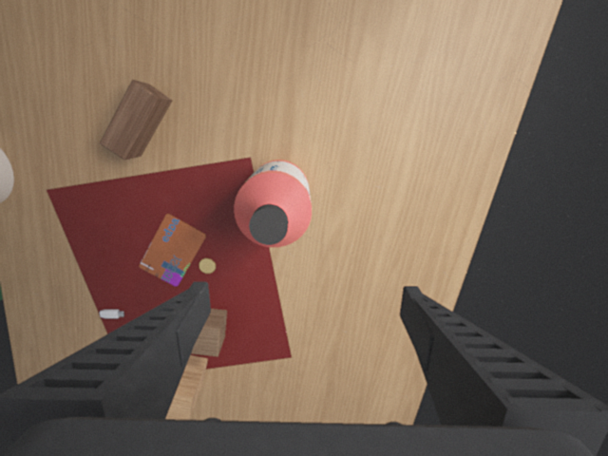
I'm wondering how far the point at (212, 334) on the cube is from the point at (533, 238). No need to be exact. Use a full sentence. In the real scene, the point at (212, 334) on the cube and the point at (533, 238) are separated by 144 centimeters, point to point.
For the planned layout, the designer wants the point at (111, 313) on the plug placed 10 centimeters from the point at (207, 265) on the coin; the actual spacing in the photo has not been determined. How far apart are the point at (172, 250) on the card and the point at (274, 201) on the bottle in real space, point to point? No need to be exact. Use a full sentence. From the point at (172, 250) on the card to the point at (274, 201) on the bottle it is 21 centimeters.
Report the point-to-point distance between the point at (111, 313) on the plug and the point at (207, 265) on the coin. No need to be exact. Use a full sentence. The distance from the point at (111, 313) on the plug to the point at (207, 265) on the coin is 15 centimeters.
